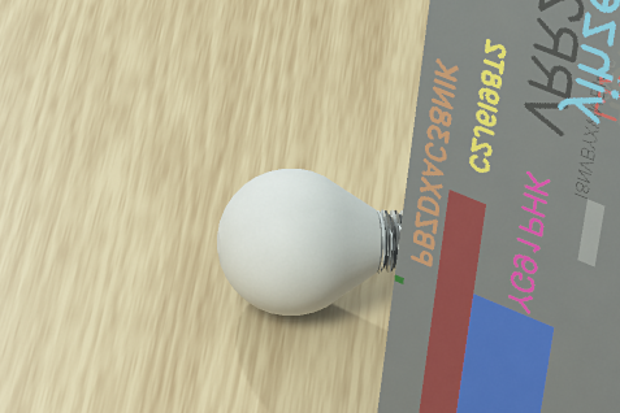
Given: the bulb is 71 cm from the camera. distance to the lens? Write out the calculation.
Distance = 71.0 cm (your figure)
There's nothing to calculate: the depth is 71.0 cm.
